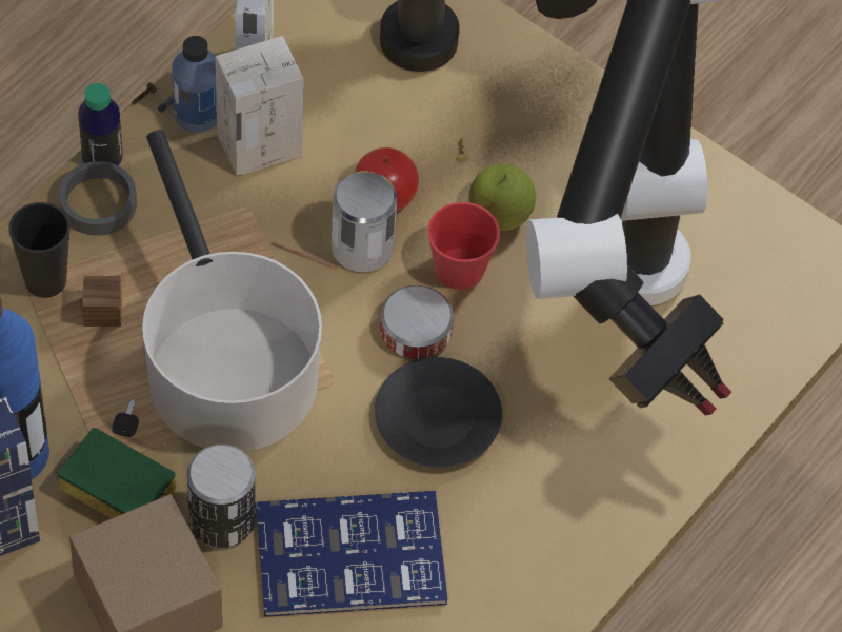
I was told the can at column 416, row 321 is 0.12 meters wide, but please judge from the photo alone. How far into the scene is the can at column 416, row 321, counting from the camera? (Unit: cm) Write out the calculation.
True span ≈ 8.4 cm
Edges: (380, 322), (453, 322)
Apparent span = 453 - 380 = 73 px
Focal length ≈ 2790 px
Distance = focal length · true span / apparent span = 2790 · 8.4 / 73 = 321.0 cm
